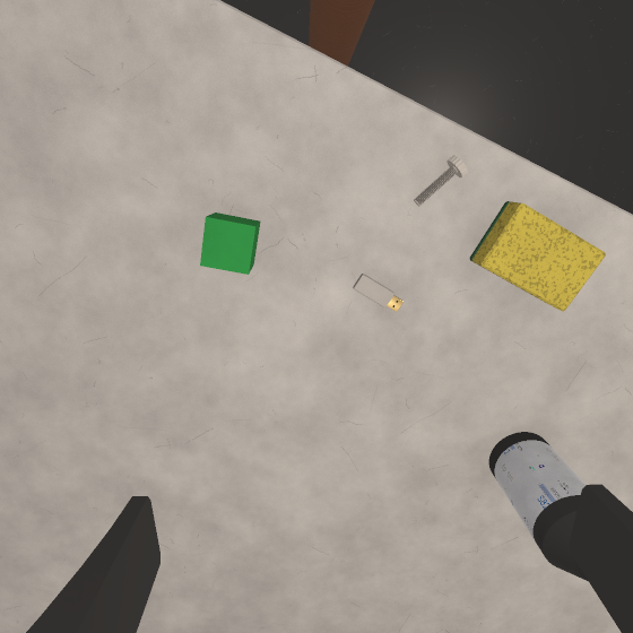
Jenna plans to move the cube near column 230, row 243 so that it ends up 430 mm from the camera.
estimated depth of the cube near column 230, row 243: 344 mm
